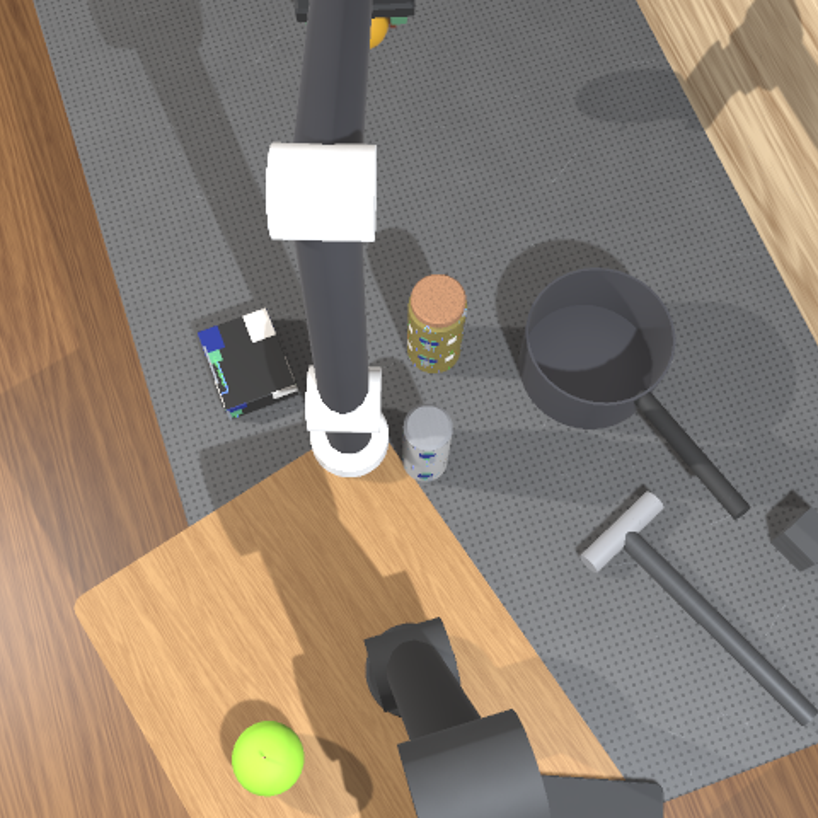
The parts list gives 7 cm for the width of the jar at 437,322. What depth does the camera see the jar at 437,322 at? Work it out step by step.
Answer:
Actual span = 7.0 cm, as given
Edge pixels: (408, 323), (464, 323)
Span in the image = 464 − 408 = 56 px
Focal length ≈ 1060 px
Depth = focal length × actual span ÷ span in the image = 1060 × 7.0 ÷ 56 = 132.5 cm
